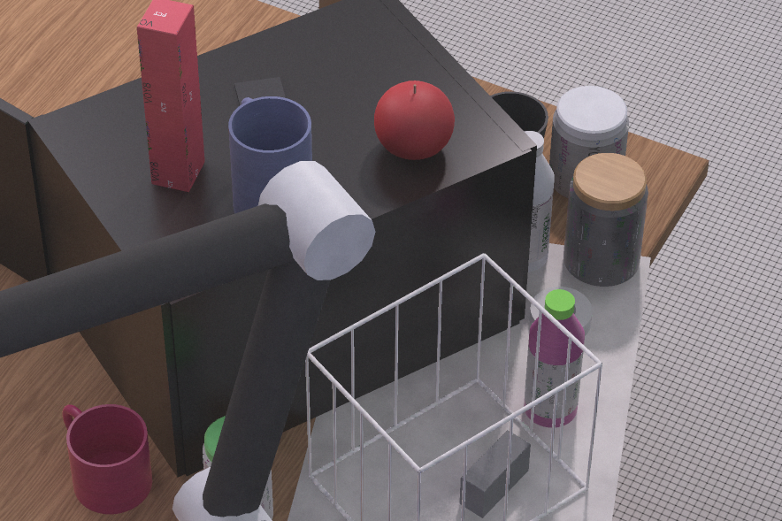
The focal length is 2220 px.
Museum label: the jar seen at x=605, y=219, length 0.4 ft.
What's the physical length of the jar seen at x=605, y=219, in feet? 0.4
